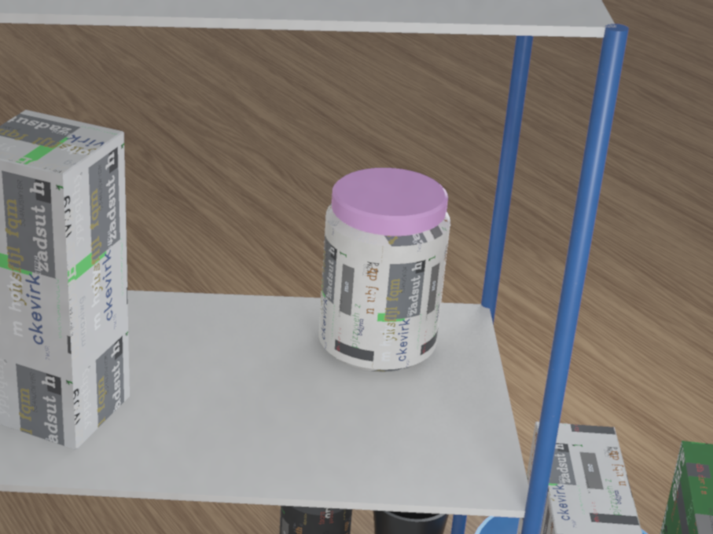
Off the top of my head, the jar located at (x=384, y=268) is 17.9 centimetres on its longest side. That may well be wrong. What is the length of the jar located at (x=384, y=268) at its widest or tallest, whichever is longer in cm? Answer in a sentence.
The span of the jar located at (x=384, y=268) along its longest direction is 14.2 centimetres.
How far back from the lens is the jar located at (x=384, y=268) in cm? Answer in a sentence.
In camera coordinates, the jar located at (x=384, y=268) has a depth of 92.7 centimetres.
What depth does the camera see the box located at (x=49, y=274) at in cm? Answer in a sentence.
Seen from the camera, the box located at (x=49, y=274) lies at a depth of 83.8 centimetres.
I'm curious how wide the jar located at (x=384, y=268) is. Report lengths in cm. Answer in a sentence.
The physical width of the jar located at (x=384, y=268) comes out to 8.2 centimetres.
